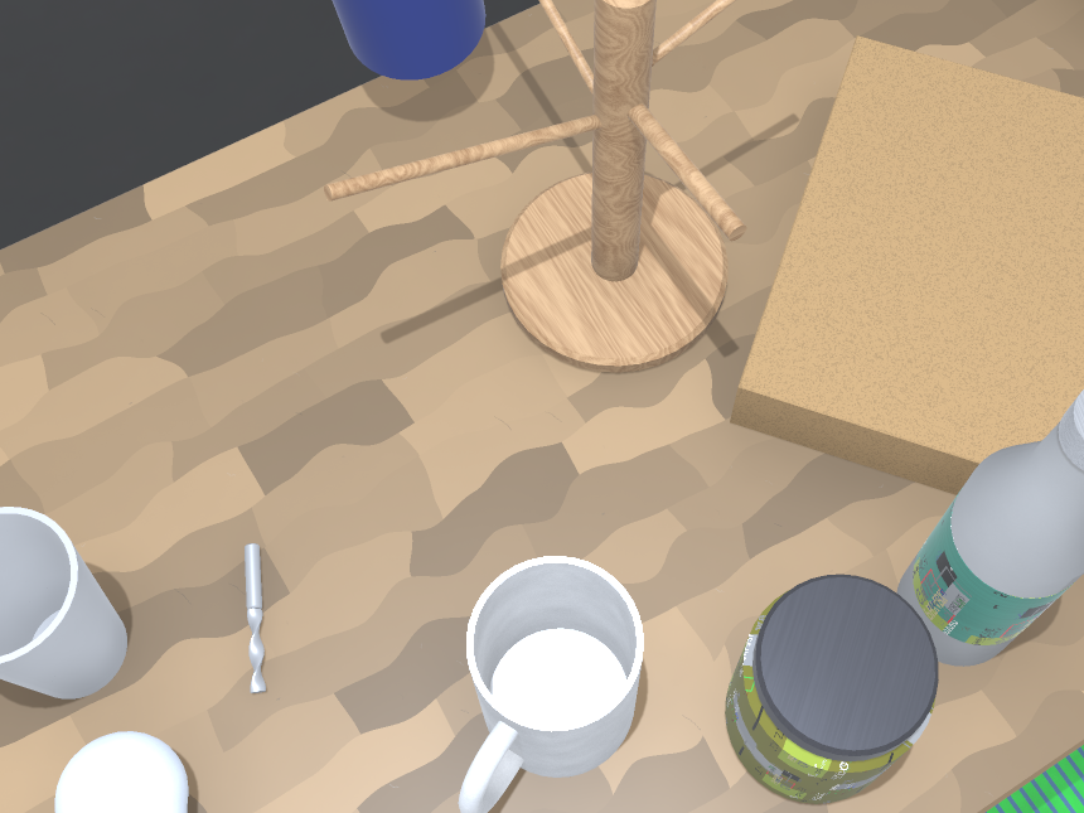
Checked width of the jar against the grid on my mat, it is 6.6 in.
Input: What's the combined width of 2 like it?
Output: 13.2 in
